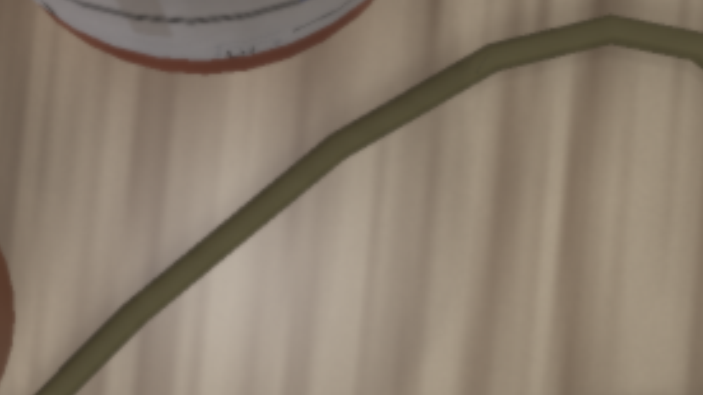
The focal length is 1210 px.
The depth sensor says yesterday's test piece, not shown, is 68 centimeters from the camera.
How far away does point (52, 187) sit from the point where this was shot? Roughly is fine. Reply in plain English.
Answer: I'd estimate 16 centimeters.
